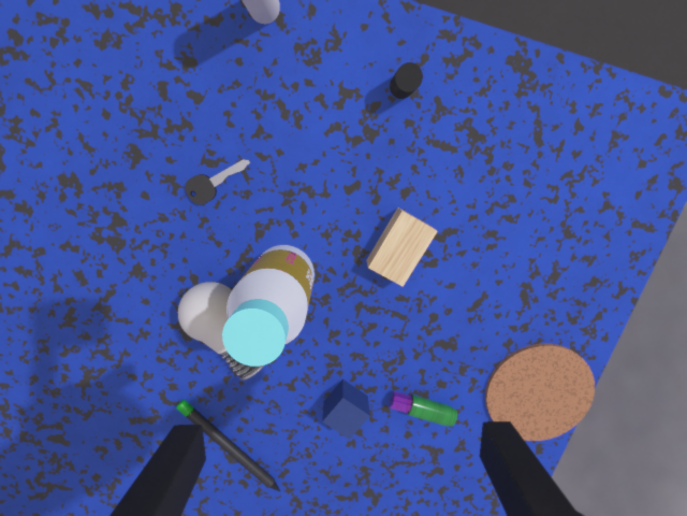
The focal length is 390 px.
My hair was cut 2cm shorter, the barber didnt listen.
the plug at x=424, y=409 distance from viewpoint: 30.3cm
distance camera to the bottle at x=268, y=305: 19cm
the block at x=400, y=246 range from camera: 26.5cm
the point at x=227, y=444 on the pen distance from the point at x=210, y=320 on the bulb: 12.7cm
